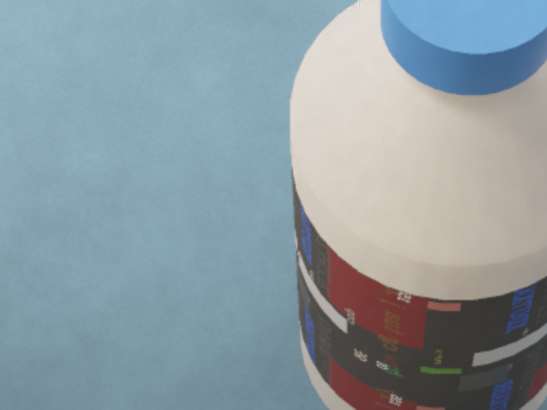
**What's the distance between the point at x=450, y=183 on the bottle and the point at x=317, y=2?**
16.6 centimetres.

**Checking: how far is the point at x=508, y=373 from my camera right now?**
35.9 centimetres.

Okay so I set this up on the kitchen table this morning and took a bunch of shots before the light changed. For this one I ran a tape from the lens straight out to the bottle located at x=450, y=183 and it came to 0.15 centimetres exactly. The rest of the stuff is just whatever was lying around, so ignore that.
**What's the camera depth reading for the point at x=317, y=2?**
45.5 centimetres.

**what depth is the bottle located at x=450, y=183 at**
Roughly 29.8 centimetres. The 0.15 centimetres figure must have the wrong number or unit.

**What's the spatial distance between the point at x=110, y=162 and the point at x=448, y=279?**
14.5 centimetres.

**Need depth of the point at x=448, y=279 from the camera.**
31.2 centimetres.

